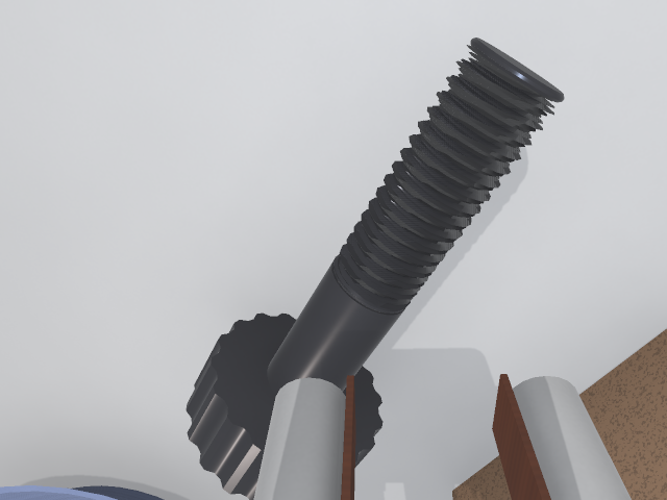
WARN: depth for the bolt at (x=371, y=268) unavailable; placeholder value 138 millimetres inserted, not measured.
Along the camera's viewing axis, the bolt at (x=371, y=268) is 102 millimetres out.
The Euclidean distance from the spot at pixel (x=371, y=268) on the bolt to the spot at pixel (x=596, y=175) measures 60 millimetres.
